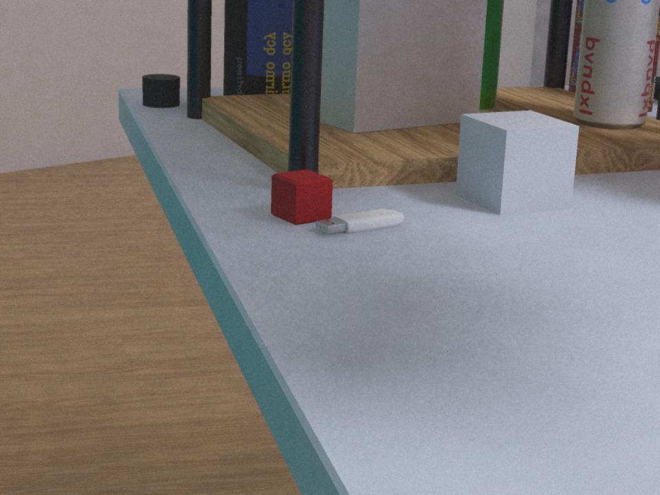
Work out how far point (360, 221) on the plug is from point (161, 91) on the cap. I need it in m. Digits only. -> 0.373
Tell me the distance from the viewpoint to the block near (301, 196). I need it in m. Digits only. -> 0.687
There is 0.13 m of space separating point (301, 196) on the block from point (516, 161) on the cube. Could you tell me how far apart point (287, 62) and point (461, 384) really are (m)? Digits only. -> 0.561
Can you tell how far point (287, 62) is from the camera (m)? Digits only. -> 1.002
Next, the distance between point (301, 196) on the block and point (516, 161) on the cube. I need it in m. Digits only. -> 0.13
